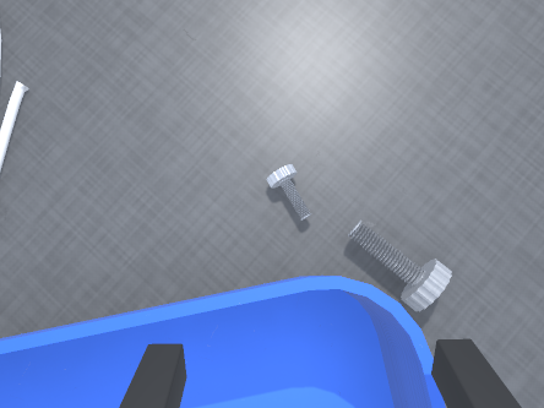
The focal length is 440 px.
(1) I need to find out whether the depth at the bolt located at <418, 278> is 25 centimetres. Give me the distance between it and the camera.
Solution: around 19.1 centimetres
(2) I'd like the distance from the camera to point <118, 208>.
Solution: around 21.7 centimetres
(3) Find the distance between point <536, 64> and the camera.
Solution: around 22.2 centimetres
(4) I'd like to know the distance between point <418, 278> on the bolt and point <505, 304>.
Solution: around 4.9 centimetres
